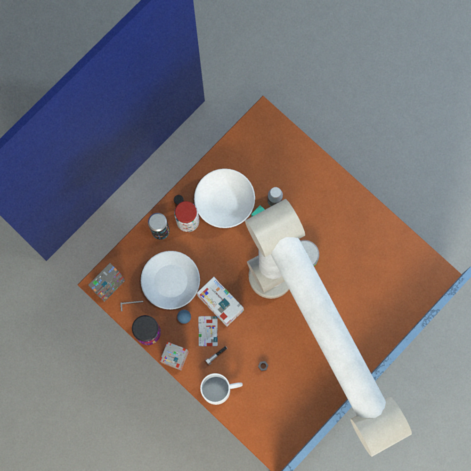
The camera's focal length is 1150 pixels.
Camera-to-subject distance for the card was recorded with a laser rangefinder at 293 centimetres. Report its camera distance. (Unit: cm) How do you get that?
Distance from the camera ≈ 293.0 cm (from the question)
So the depth is 293.0 cm.
